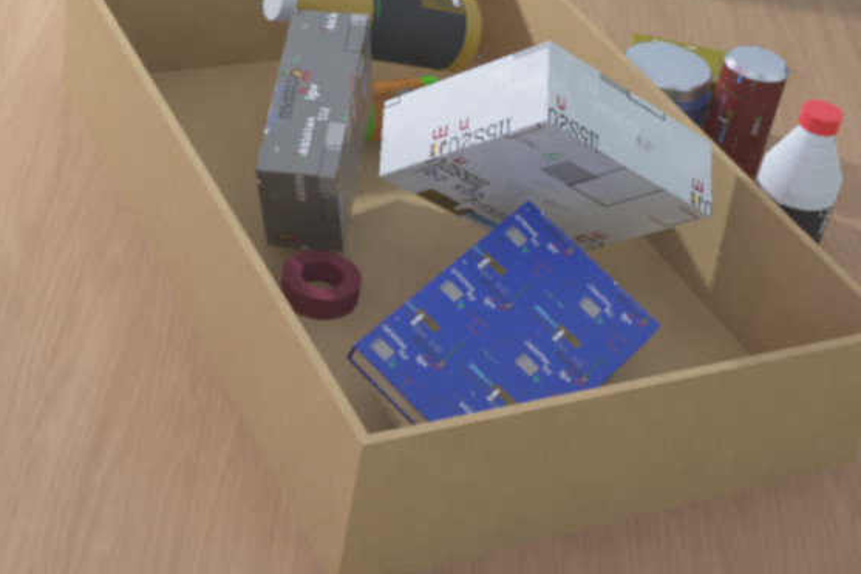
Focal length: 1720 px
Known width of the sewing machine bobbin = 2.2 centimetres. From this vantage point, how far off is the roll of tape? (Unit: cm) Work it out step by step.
Physical size ≈ 5.8 cm
Edge pixels: (281, 279), (359, 291)
Size in the image = √((359 - 281)² + (291 - 279)²) = 79 px
Distance from the camera = focal length · physical size / size in the image = 1720 · 5.8 / 79 = 126.3 cm
